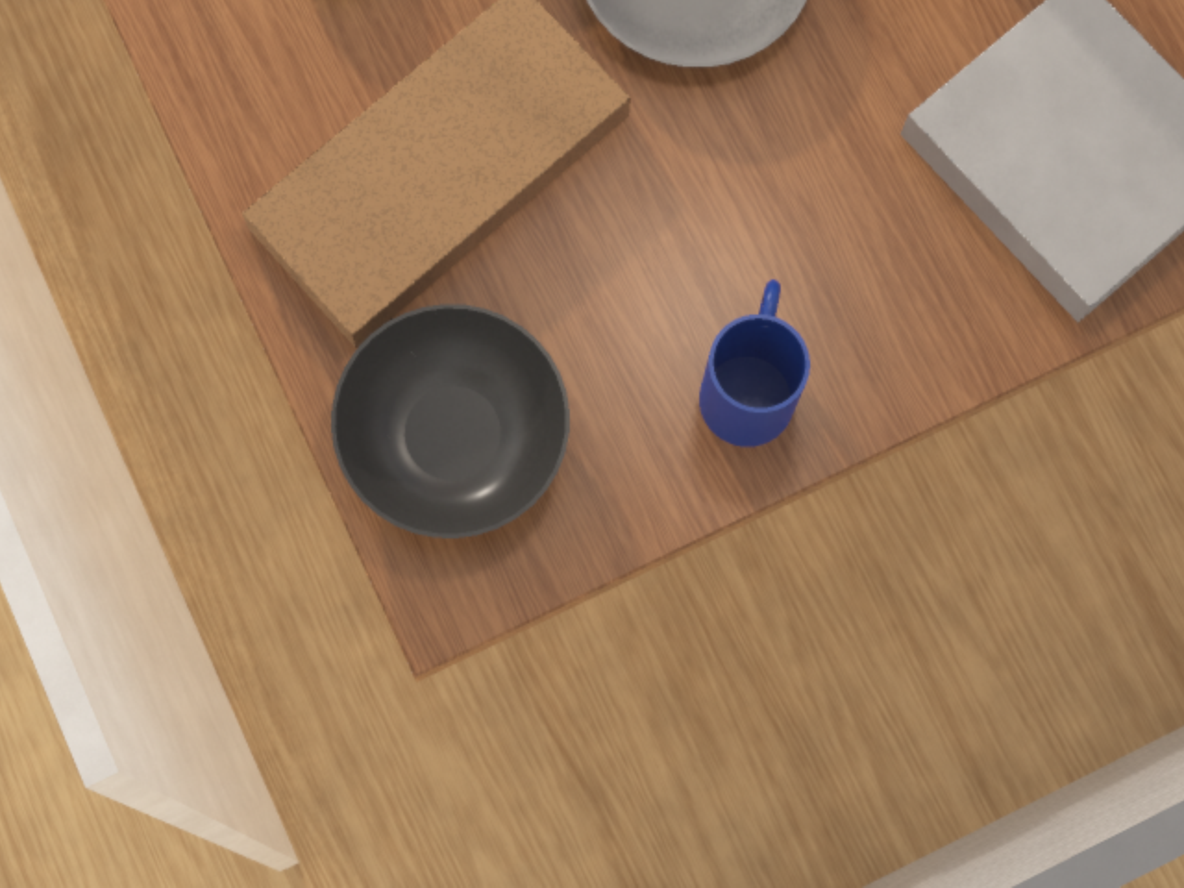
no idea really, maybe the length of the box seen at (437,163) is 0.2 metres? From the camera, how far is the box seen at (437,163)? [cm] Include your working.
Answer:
Actual size ≈ 26.0 cm
Endpoints: (297, 282), (577, 43)
Size in the image = √((577 − 297)² + (282 − 43)²) = 368 px
Focal length ≈ 2530 px
Depth = focal length × actual size ÷ size in the image = 2530 × 26.0 ÷ 368 = 178.8 cm
